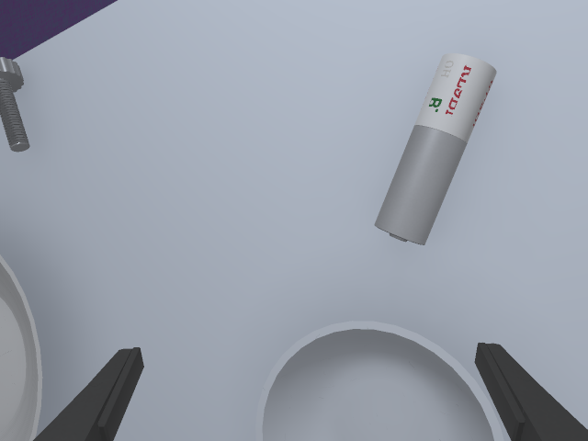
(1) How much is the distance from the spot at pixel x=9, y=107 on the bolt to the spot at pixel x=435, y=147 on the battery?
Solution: 23.2 cm
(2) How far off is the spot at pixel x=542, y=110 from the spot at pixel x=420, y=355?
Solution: 10.3 cm
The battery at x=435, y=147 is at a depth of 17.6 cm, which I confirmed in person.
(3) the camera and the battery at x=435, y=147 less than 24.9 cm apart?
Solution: yes
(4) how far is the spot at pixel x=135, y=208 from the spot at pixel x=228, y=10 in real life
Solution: 10.9 cm
